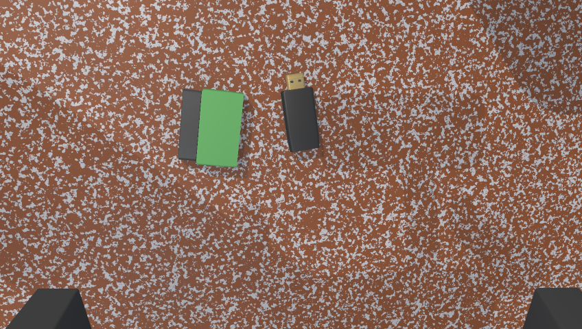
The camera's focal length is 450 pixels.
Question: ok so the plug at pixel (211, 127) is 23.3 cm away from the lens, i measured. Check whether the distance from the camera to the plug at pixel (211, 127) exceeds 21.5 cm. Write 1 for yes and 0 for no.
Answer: 1

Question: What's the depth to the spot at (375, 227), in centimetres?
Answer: The depth of the spot at (375, 227) is 26.9 cm.

